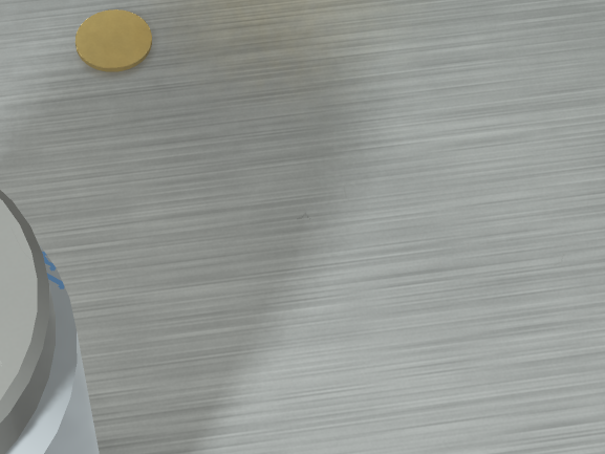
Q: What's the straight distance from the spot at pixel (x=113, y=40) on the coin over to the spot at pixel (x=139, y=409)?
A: Approximately 12.3 cm.
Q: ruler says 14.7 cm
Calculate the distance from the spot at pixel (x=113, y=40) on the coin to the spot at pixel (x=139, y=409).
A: Straight line: 14.7 cm.
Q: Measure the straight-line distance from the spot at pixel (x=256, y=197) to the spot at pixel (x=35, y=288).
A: It comes to 19.7 cm.
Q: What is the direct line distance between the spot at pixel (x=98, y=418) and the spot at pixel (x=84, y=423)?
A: It comes to 10.8 cm.
